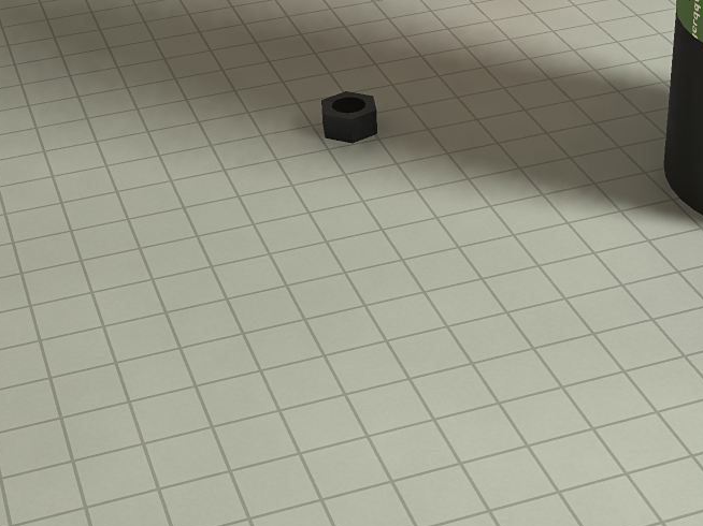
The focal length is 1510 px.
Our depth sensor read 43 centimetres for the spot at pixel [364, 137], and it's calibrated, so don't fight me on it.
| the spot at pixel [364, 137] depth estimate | 43 centimetres |
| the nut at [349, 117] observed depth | 42 centimetres |
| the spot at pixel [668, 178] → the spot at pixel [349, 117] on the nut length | 9 centimetres |
